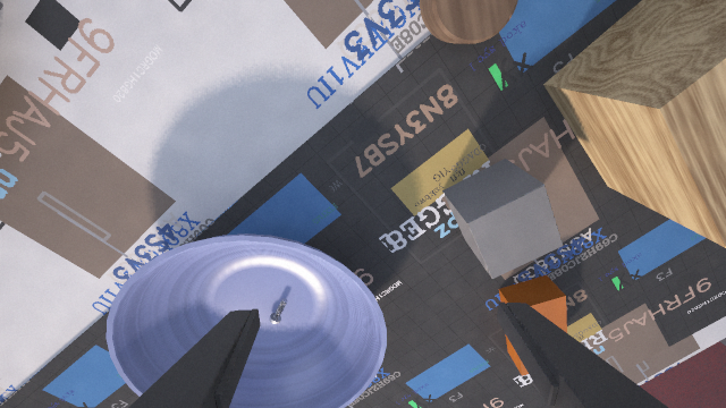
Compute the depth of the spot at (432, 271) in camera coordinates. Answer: 9.3 inches
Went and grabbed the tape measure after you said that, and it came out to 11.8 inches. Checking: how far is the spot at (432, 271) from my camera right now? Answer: 11.8 inches
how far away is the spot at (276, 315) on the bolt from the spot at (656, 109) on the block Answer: 11 inches
